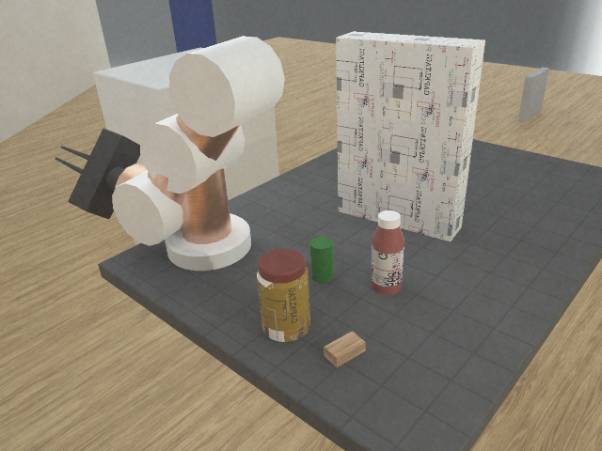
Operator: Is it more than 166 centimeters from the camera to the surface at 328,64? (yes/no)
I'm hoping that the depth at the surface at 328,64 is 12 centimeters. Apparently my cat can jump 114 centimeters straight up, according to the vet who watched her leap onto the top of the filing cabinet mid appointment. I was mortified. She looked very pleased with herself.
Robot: Yes.
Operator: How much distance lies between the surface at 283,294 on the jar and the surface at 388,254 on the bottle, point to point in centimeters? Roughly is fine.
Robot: 17 centimeters.
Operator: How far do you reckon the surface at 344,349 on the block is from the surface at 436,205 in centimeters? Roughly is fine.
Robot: 33 centimeters.
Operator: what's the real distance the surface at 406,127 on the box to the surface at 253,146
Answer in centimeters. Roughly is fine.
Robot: 133 centimeters.
